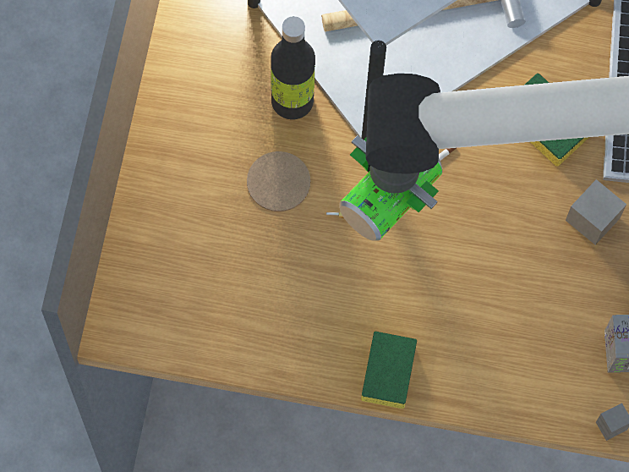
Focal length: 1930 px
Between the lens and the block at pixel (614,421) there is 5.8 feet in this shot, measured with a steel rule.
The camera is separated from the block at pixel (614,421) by 5.8 feet.
